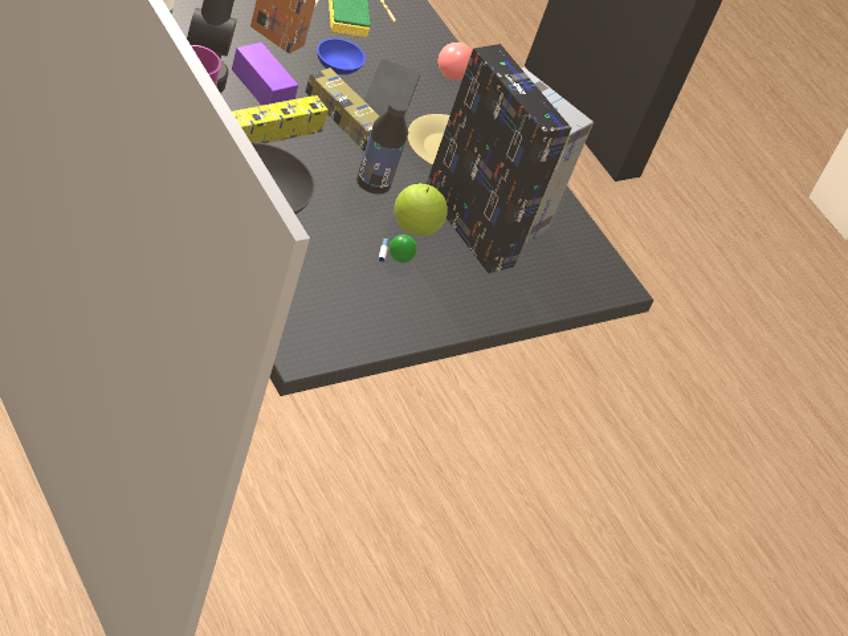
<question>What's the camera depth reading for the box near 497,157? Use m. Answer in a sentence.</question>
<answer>It's about 2.51 meters away.</answer>
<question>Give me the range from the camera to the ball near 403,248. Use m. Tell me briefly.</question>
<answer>Somewhere near 2.53 meters.</answer>
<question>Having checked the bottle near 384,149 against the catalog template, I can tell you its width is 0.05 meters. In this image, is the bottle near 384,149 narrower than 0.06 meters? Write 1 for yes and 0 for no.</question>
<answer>1</answer>
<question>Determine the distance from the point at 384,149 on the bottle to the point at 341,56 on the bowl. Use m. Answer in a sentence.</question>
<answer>It comes to 0.33 meters.</answer>
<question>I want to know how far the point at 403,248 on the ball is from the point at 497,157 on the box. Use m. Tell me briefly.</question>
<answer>0.19 meters</answer>
